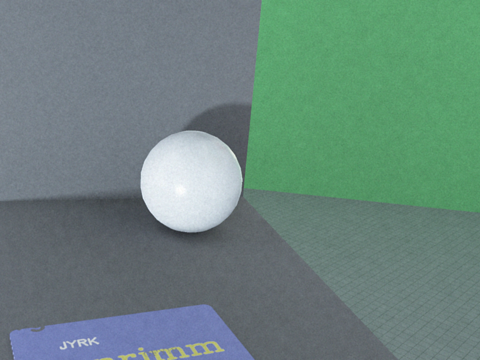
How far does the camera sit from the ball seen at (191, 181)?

12.5 in

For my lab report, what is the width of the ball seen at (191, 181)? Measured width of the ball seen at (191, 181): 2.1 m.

I think there's been a mix-up: it looks like 2.1 in, not 2.1 m.

